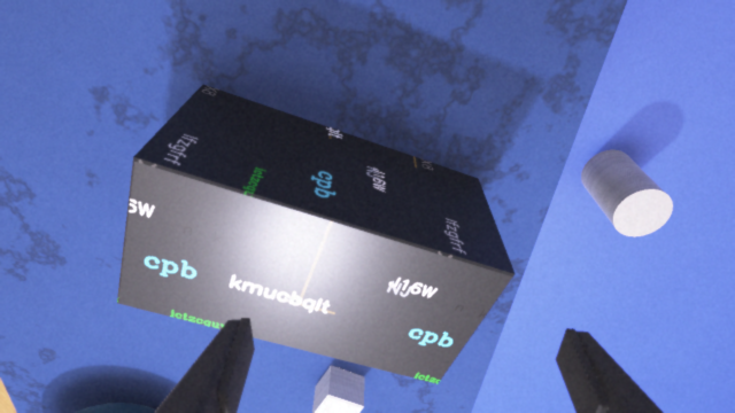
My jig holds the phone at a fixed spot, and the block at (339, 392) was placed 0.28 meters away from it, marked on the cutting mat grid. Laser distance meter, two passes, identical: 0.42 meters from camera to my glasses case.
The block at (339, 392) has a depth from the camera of 0.28 meters.
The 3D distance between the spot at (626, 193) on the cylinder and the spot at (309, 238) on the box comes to 0.13 meters.
